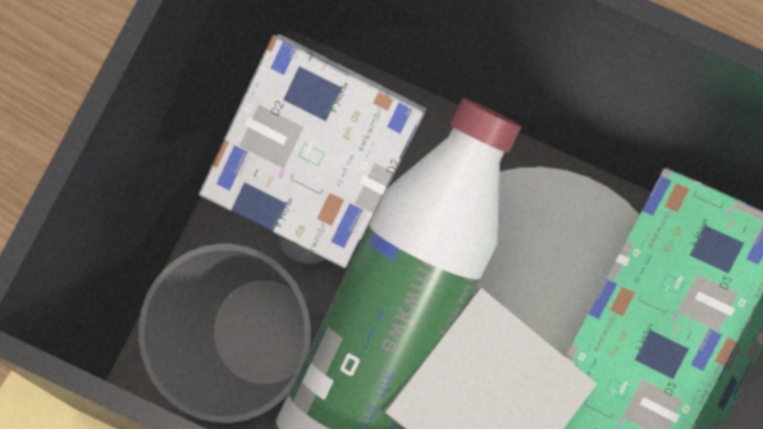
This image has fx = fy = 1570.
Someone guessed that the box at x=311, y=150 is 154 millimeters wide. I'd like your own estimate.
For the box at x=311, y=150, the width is 76 millimeters.
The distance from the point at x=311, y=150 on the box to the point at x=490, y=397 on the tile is 141 millimeters.
